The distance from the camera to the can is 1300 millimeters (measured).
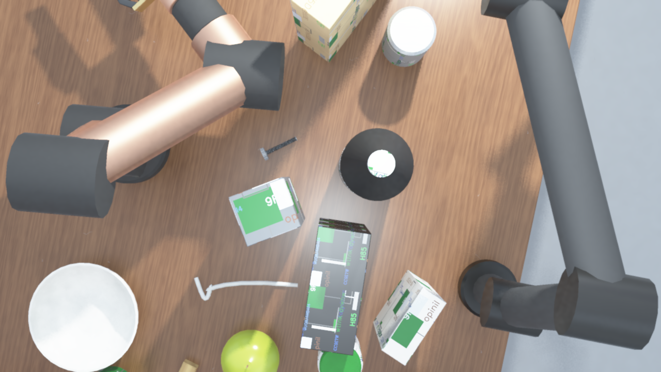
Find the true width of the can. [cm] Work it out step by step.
Depth ≈ 130.0 cm (as stated)
Edges: (386, 27), (431, 45)
Size in pixels = √((431 − 386)² + (45 − 27)²) = 48 px
Focal length ≈ 820 px
Actual size = depth × size in pixels ÷ focal length = 130.0 × 48 ÷ 820 = 7.6 cm
